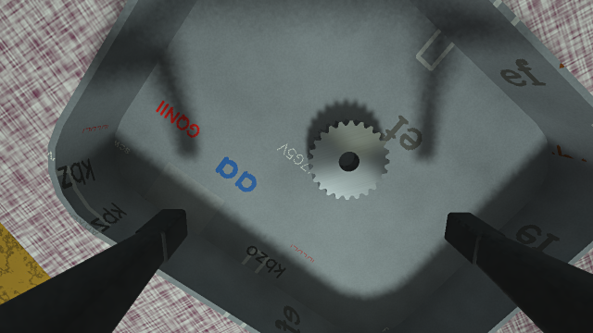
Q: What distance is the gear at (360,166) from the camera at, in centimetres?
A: 12.7 cm
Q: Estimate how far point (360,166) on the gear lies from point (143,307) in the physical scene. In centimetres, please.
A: 14.4 cm
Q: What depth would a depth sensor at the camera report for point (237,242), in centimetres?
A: 14.7 cm
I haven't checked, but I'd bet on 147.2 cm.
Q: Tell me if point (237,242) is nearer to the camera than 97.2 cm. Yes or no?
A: Yes
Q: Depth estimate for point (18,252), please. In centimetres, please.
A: 94 cm
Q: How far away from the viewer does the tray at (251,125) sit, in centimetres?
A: 13.2 cm
